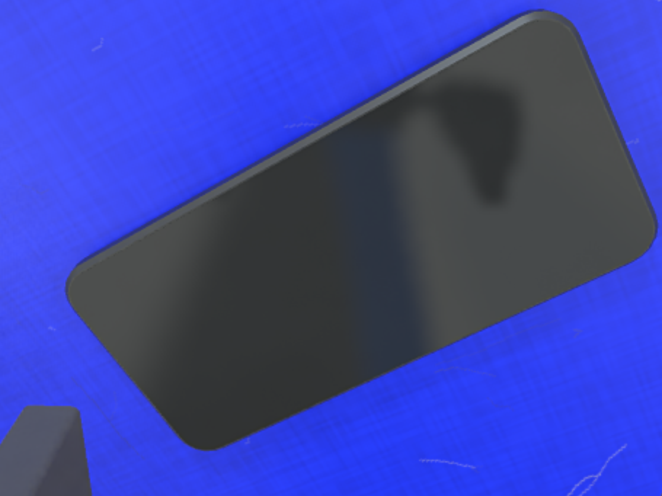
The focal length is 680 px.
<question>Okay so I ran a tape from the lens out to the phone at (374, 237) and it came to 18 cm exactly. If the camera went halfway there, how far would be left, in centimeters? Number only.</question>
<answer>9</answer>
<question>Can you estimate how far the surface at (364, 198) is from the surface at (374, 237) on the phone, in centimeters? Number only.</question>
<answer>1.2</answer>
